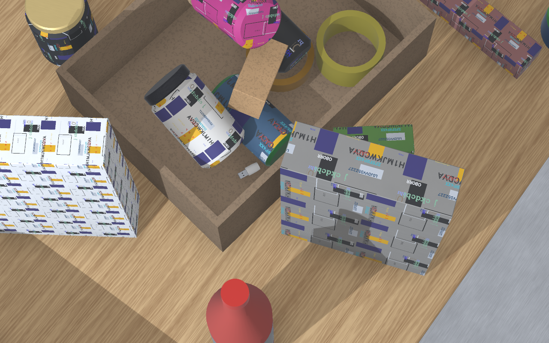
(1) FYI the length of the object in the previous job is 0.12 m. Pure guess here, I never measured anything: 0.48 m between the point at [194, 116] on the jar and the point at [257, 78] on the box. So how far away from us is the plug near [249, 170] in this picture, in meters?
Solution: Looks like 1.56 m.
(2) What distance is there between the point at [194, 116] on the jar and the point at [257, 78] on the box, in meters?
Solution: 0.09 m
